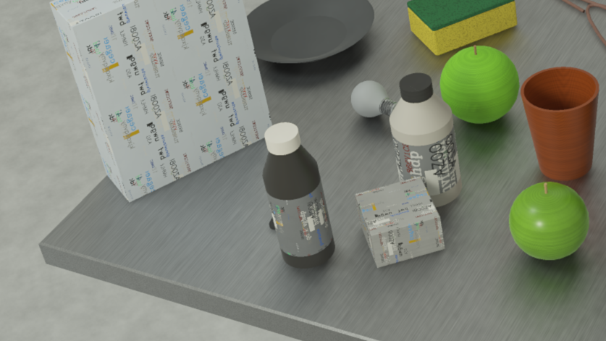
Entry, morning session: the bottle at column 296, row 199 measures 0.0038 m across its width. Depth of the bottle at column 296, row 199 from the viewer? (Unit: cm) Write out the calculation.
0.0038 m can't be right, so I'll go by the picture.
Physical size ≈ 4.9 cm
Edges: (269, 201), (322, 189)
Size in pixels = √((322 − 269)² + (201 − 189)²) = 54 px
Focal length ≈ 1380 px
Distance from the camera = focal length × physical size / size in pixels = 1380 × 4.9 / 54 = 125.2 cm
